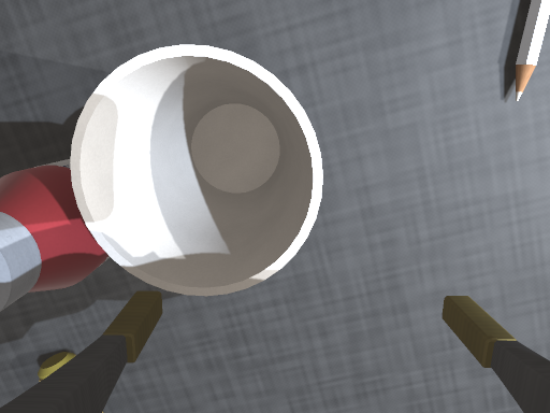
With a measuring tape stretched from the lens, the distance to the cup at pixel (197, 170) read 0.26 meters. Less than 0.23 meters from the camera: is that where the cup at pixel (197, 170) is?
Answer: Nope
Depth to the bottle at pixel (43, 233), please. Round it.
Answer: 0.15 meters
